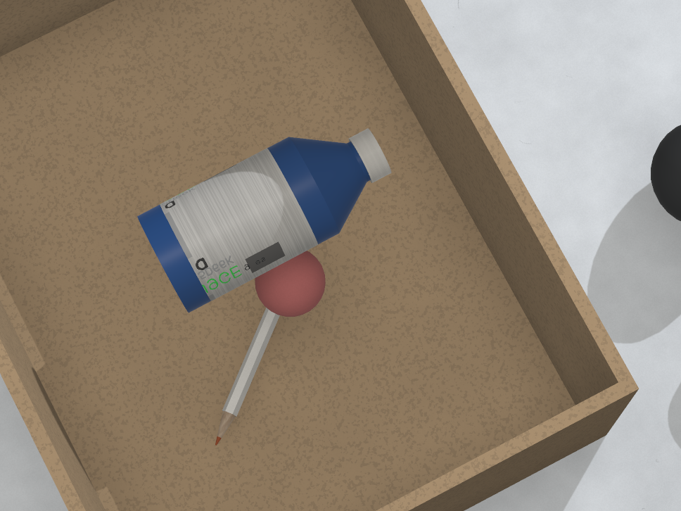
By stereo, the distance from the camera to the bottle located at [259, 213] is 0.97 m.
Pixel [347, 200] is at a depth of 0.98 m.
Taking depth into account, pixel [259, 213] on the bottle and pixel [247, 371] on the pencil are 0.09 m apart.
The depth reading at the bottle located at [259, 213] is 0.97 m.
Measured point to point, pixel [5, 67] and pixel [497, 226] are 0.26 m apart.
